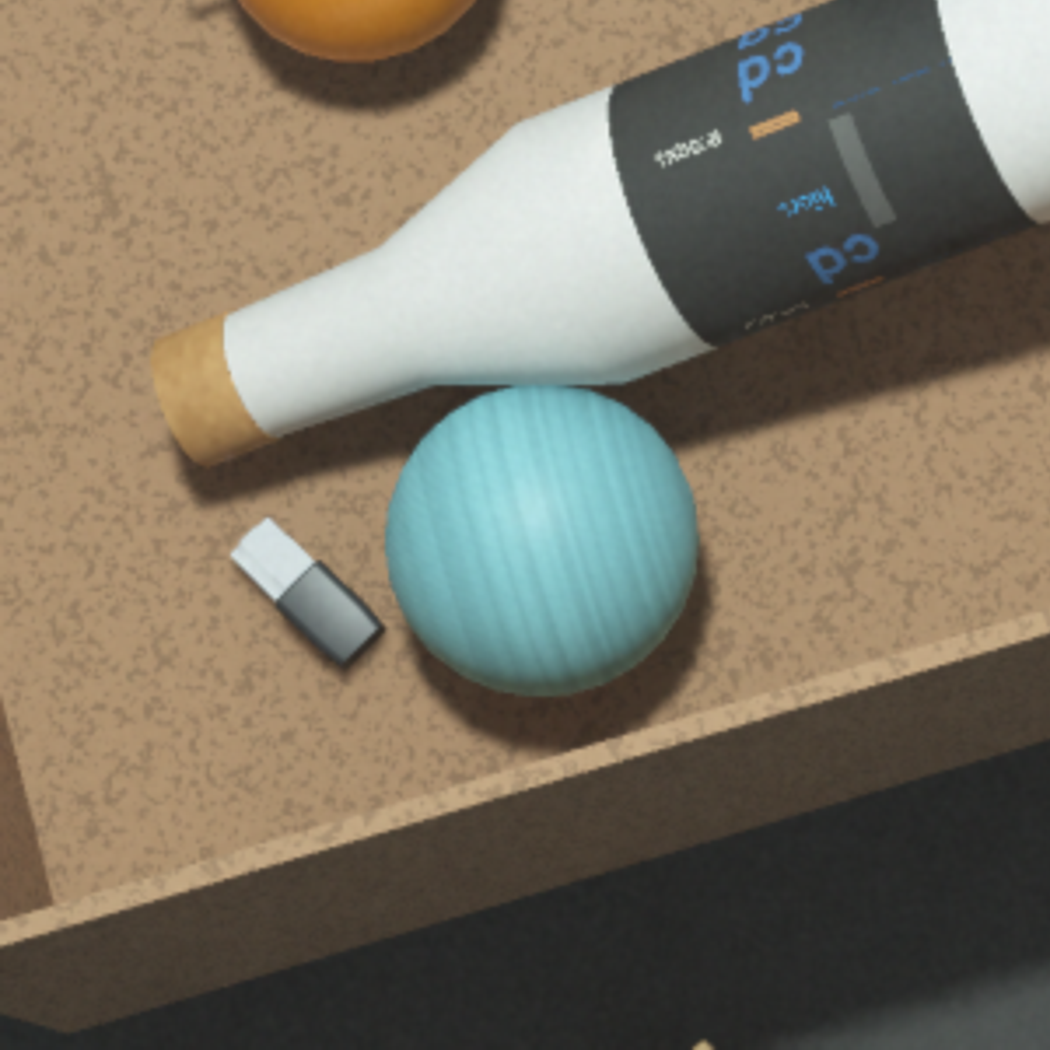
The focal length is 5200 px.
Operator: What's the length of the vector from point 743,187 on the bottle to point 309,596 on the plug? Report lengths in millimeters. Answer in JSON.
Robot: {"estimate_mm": 145}
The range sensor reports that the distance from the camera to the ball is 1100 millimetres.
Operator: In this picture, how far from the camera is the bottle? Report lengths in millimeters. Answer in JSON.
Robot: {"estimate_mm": 1094}
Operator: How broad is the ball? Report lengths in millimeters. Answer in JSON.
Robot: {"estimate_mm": 67}
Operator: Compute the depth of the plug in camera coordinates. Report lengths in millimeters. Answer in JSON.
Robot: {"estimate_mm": 1153}
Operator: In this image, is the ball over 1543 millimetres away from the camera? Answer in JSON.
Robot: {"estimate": false}
